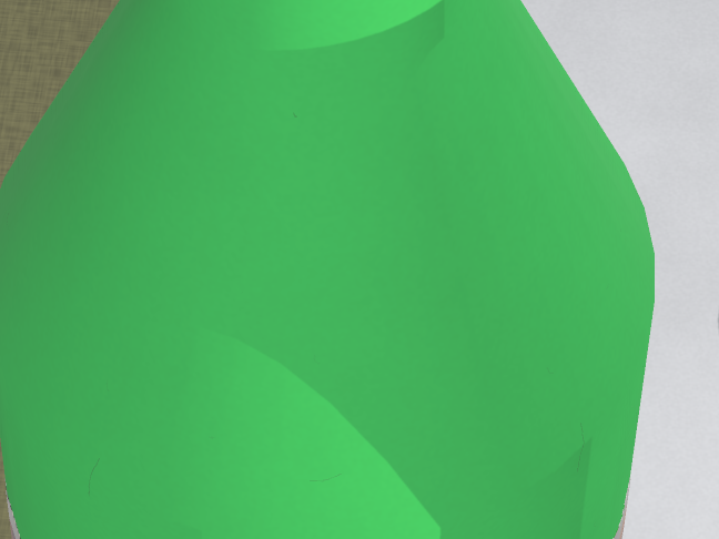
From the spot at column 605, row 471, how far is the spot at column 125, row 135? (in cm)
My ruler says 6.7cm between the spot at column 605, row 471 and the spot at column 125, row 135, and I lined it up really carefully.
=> 6.7cm
